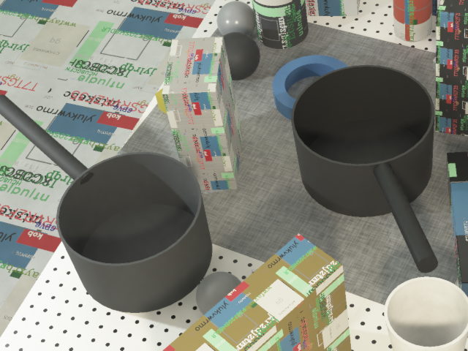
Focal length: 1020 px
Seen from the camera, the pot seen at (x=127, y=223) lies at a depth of 126.8 centimetres.
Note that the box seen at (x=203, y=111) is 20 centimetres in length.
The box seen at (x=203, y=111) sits 121.4 centimetres from the camera.
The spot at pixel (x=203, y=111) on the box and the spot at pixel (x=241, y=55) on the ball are 21.7 centimetres apart.
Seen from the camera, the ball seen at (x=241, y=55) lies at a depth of 140.6 centimetres.
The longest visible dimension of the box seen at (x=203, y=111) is 20 centimetres.
